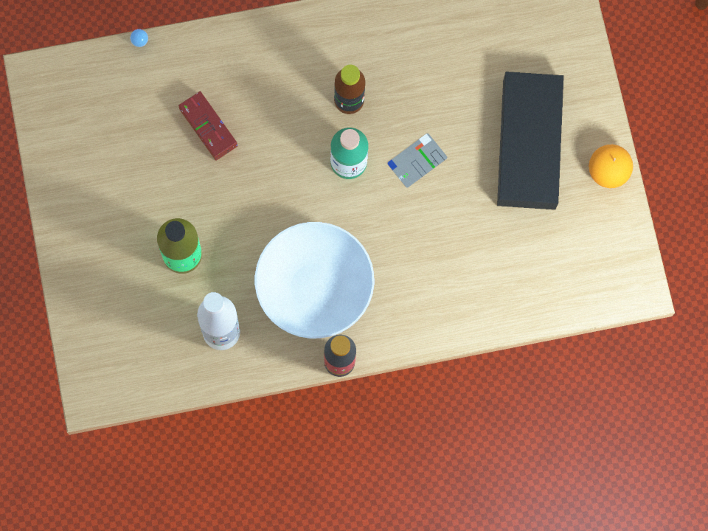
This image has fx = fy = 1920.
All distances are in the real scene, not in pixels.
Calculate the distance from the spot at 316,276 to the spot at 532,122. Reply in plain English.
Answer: I get 0.43 m.
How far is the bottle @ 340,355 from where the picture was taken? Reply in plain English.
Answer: I'd estimate 2.93 m.
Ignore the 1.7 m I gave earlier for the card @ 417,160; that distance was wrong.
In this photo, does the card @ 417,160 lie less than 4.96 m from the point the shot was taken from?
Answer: yes
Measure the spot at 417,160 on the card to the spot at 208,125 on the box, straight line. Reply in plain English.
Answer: My estimate is 0.35 m.
